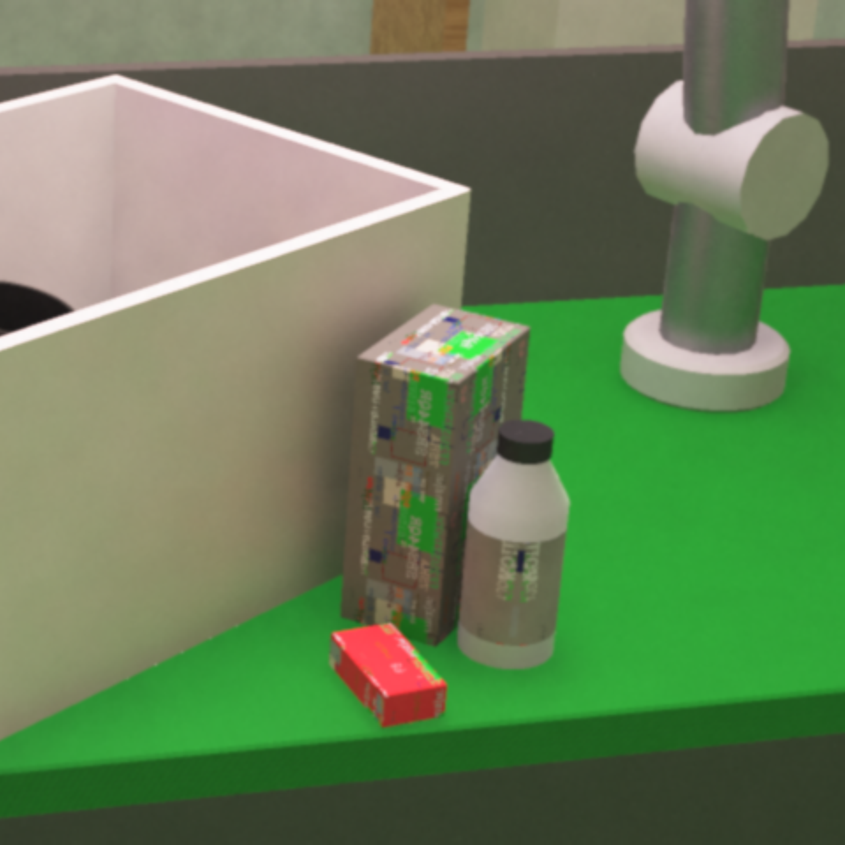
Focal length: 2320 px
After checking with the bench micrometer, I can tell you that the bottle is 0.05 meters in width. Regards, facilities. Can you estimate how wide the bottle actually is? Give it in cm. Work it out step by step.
True span: about 5.0 cm (from the question)
No estimate is needed, so the answer is 5.0 cm.
